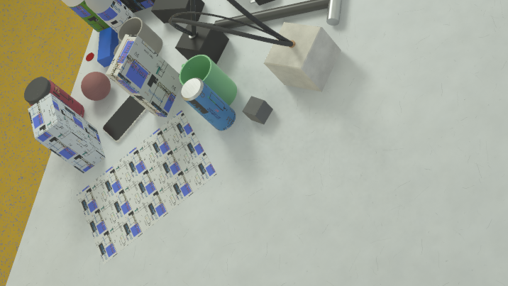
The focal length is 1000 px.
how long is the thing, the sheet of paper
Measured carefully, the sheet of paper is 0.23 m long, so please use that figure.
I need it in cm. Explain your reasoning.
Physical span ≈ 23.0 cm, as given
No estimate is needed, so the answer is 23.0 cm.
